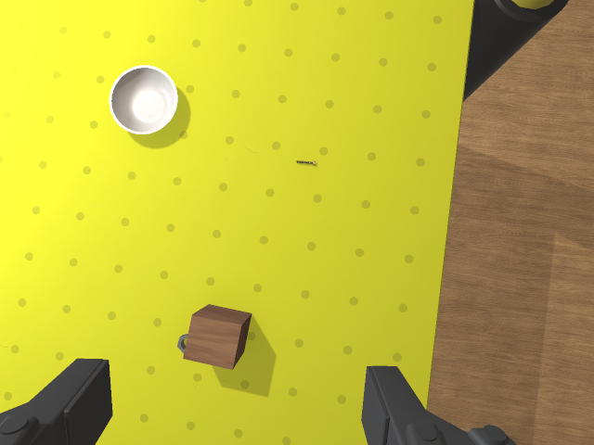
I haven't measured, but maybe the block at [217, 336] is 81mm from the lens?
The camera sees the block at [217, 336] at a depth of 387mm.
